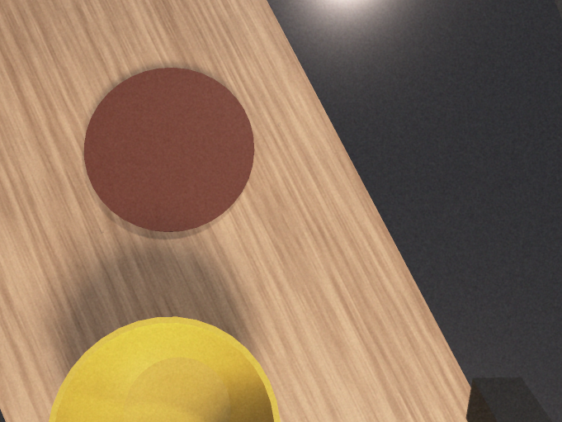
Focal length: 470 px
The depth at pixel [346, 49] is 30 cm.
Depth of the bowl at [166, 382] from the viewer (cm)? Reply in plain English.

The camera is separated from the bowl at [166, 382] by 26.1 cm.

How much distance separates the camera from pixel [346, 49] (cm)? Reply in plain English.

In camera coordinates, pixel [346, 49] has a depth of 30 cm.

